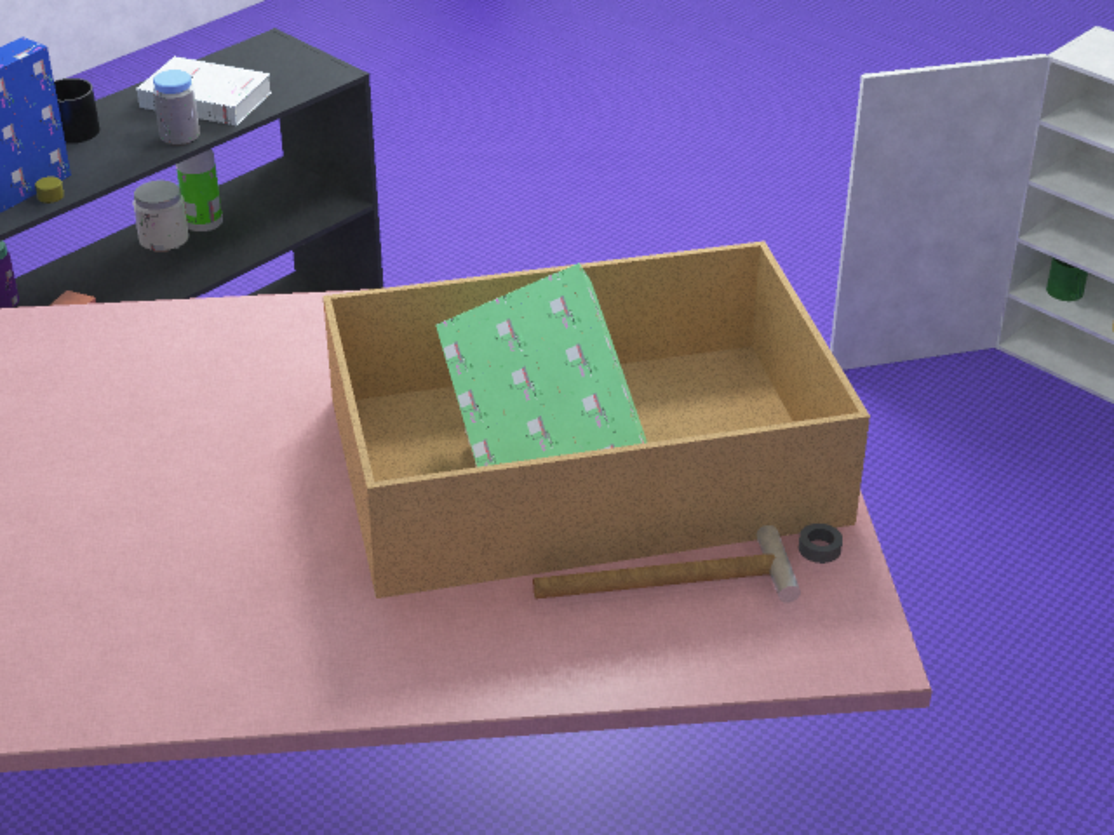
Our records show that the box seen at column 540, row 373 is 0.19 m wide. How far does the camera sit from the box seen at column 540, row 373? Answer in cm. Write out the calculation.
Actual size = 19.0 cm (given)
Edge pixels: (460, 406), (614, 352)
Apparent size = √((614 - 460)² + (406 - 352)²) = 163 px
Focal length ≈ 1820 px
Depth = focal length · actual size / apparent size = 1820 · 19.0 / 163 = 212.1 cm
